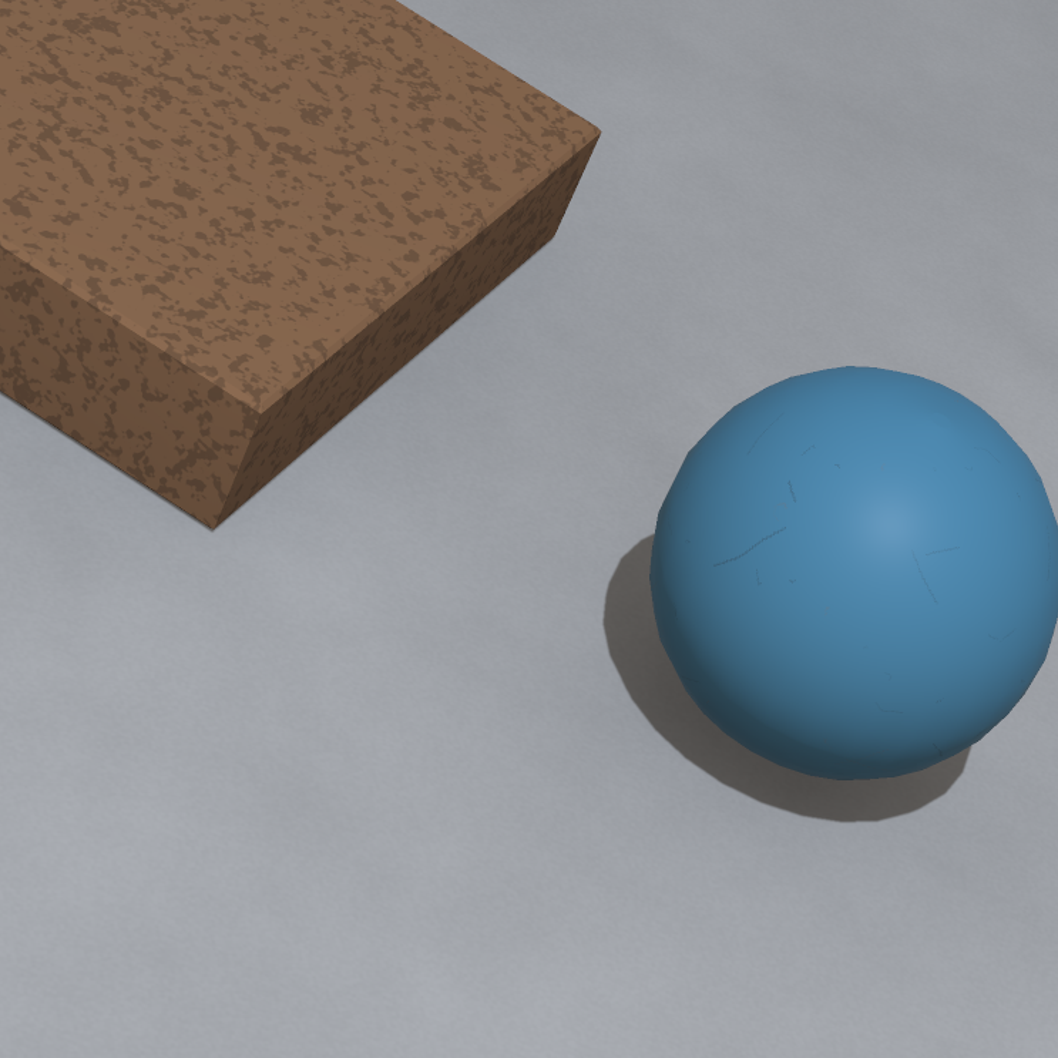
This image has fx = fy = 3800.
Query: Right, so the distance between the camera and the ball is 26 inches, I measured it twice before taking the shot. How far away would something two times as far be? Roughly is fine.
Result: 52 inches.
